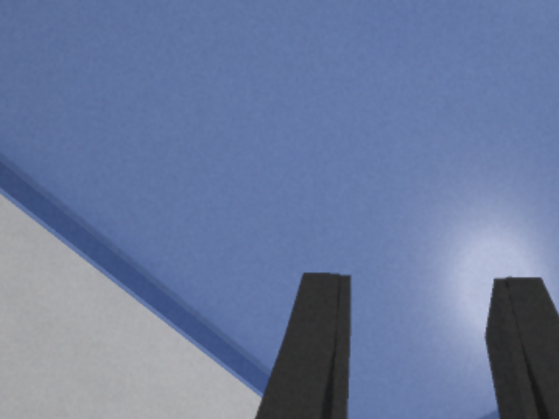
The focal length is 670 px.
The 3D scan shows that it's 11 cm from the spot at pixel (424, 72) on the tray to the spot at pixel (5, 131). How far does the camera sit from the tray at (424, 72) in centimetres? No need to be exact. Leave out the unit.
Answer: 15
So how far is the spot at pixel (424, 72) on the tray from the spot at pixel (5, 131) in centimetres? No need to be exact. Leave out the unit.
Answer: 11
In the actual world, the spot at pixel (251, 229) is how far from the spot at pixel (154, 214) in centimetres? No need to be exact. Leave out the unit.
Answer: 3
